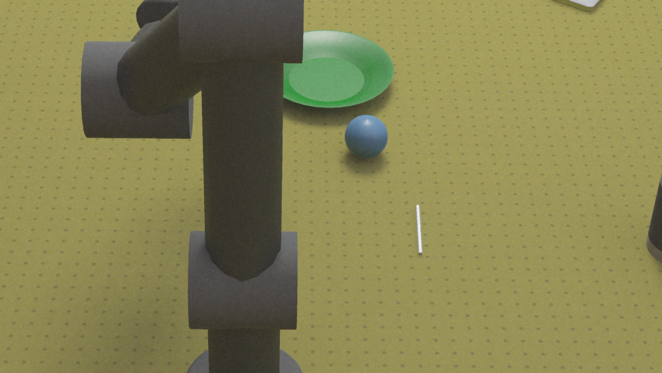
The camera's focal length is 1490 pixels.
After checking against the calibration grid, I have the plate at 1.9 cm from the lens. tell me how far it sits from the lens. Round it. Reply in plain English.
About 1.9 m, going by the photo. Is 1.9 cm a typo?
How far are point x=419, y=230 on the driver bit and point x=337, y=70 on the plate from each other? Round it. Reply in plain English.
About 0.3 m, straight-line.
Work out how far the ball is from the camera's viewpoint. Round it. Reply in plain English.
I'd say 1.8 m.
